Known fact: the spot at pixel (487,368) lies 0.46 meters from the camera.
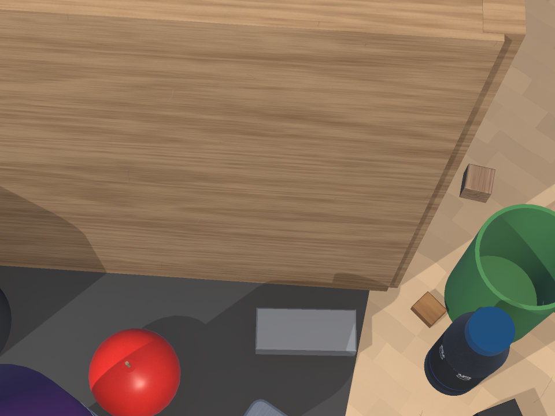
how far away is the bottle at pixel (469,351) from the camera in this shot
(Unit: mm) around 453 mm
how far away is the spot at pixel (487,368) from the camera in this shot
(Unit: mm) 460 mm
